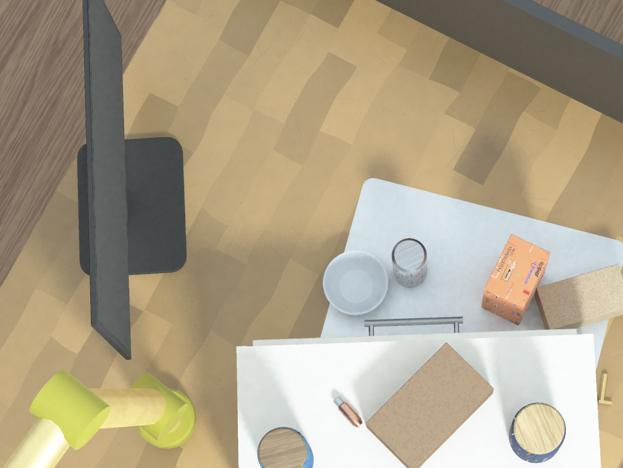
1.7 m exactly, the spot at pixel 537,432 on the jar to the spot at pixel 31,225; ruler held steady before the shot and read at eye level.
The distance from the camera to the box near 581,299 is 3.12 m.
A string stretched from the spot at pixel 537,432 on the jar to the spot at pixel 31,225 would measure 1.7 m.
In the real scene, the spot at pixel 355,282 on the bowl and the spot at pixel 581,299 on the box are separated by 0.37 m, point to point.
